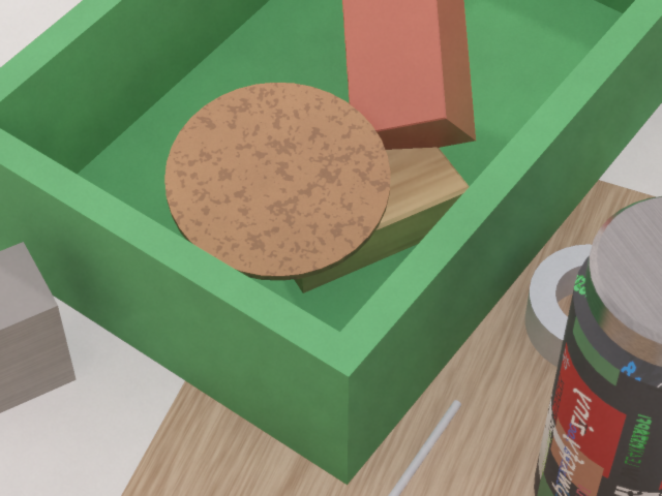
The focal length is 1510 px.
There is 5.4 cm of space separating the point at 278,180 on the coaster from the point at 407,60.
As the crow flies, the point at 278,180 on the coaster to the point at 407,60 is 5.4 cm.
